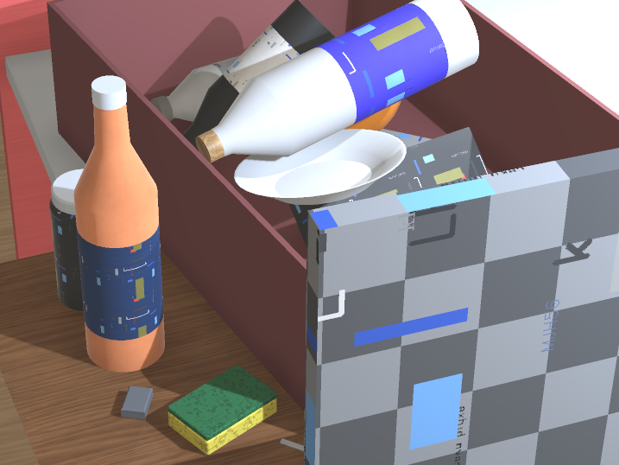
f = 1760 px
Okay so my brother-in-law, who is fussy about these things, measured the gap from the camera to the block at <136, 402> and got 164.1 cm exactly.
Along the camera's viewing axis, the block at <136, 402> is 164.1 cm out.
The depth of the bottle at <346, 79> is 177.3 cm.
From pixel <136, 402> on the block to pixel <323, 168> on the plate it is 32.4 cm.
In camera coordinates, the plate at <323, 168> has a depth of 179.6 cm.
